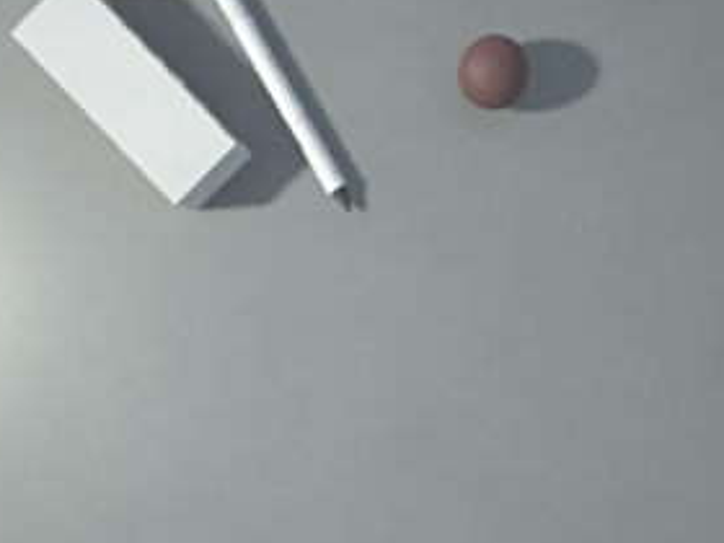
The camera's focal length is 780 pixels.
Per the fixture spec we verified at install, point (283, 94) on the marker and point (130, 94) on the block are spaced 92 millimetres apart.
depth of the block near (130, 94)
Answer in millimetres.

495 millimetres

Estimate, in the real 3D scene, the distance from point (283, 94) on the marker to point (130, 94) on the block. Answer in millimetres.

92 millimetres

